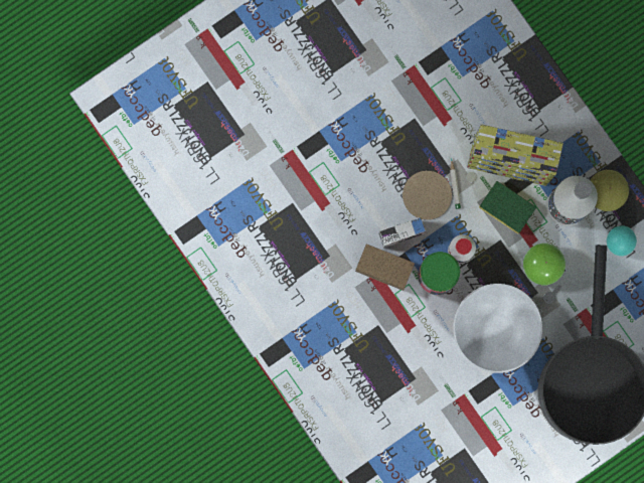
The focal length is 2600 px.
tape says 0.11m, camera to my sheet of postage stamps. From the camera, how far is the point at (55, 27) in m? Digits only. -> 5.56
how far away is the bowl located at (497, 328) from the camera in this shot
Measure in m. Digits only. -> 4.89
